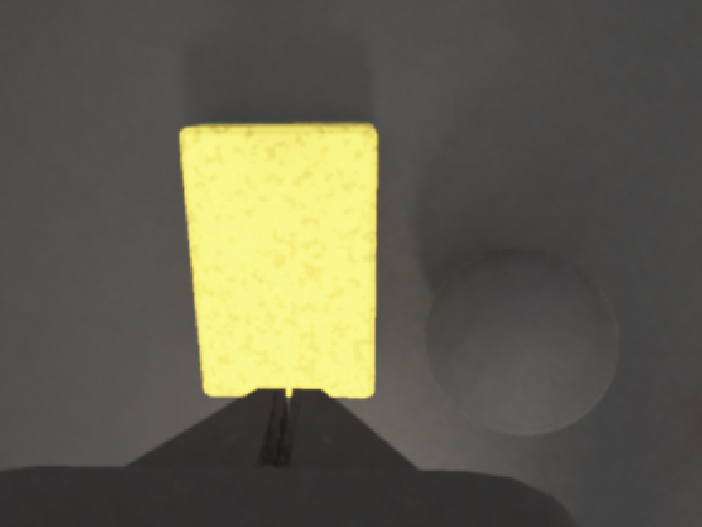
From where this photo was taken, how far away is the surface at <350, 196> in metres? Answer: 0.166 metres
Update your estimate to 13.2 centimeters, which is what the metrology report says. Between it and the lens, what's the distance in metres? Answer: 0.132 metres
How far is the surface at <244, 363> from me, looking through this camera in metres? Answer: 0.145 metres
